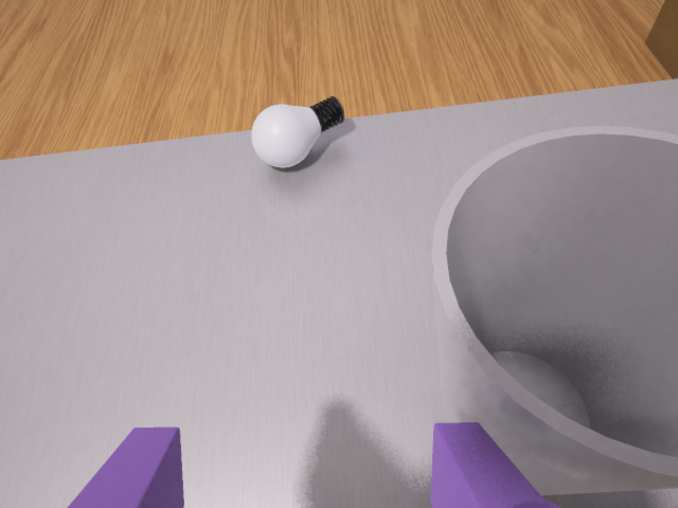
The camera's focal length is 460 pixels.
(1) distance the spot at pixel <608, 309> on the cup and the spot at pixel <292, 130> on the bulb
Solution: Roughly 17 centimeters.
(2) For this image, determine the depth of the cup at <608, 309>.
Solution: Roughly 15.5 centimeters.
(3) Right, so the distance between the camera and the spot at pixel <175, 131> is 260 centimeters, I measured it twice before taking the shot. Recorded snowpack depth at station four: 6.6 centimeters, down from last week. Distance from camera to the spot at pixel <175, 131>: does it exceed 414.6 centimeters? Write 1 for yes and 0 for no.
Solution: 0
